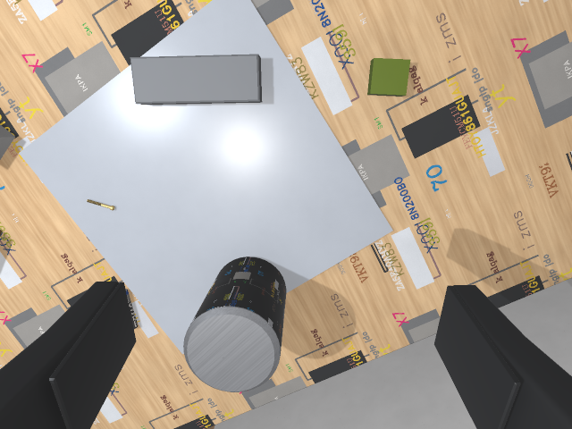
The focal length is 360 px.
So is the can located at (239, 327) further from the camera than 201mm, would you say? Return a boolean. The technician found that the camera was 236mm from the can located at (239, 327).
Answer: True
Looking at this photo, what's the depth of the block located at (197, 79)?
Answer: 275mm
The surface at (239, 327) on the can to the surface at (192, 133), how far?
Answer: 164mm
